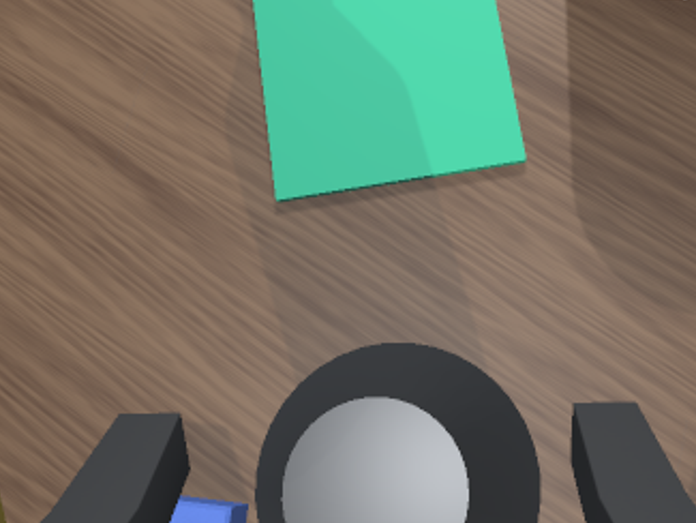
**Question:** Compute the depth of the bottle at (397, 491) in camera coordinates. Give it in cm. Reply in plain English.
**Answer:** Close to 13.7 cm.

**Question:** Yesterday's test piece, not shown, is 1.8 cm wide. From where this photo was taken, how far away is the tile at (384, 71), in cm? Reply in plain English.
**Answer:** It's roughly 30.8 cm from the lens.

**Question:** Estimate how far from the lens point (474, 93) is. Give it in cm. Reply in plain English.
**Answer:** It's about 30.1 cm away.

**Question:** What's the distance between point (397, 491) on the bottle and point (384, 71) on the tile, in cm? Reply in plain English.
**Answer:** Straight line: 20 cm.

